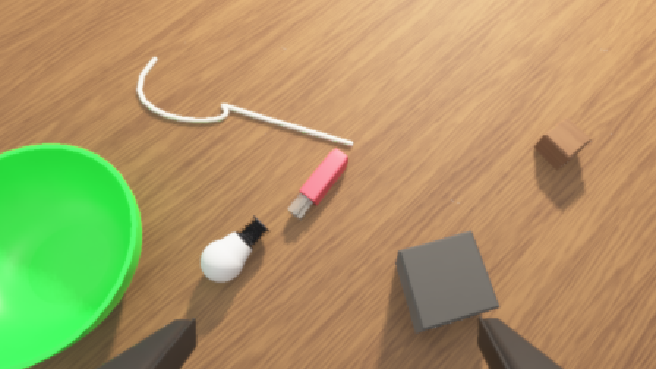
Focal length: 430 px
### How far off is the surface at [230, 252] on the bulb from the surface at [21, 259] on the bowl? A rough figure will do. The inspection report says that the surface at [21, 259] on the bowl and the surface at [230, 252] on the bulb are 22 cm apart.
22 cm

